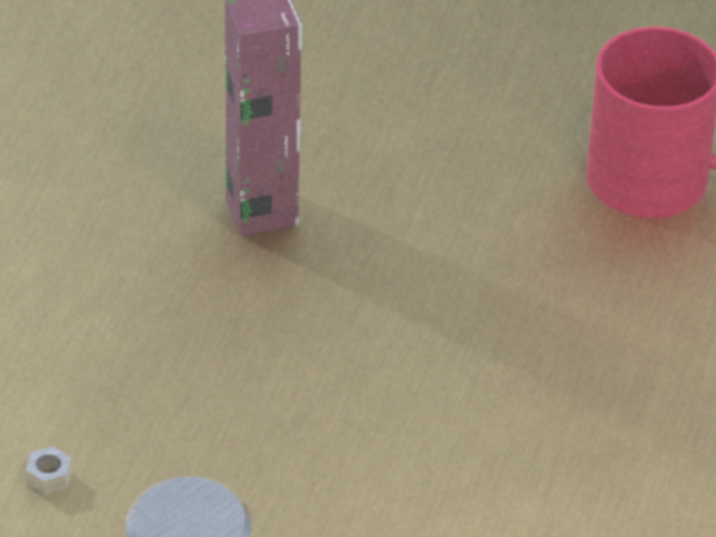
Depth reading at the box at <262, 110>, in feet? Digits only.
7.7
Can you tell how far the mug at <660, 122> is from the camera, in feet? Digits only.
7.8
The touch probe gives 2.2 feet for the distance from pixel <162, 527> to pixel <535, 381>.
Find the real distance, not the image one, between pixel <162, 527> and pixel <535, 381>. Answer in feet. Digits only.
2.2
